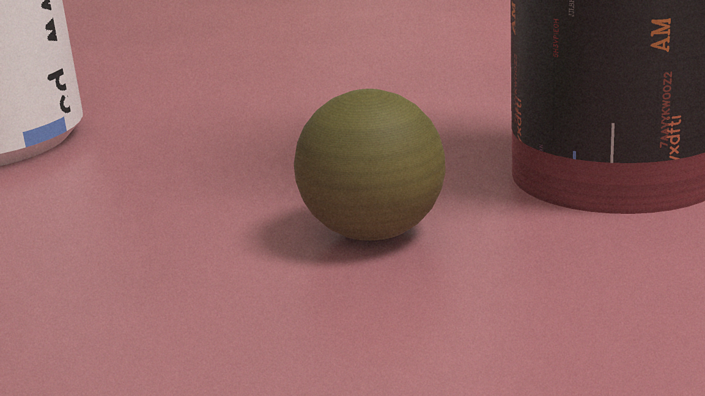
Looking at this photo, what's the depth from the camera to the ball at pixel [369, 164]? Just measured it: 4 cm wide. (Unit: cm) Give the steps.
Actual span = 4.0 cm (as stated)
Edges: (315, 111), (422, 218)
Apparent span = √((422 − 315)² + (218 − 111)²) = 151 px
Focal length ≈ 1040 px
Distance from the camera = focal length × actual span ÷ apparent span = 1040 × 4.0 ÷ 151 = 27.5 cm
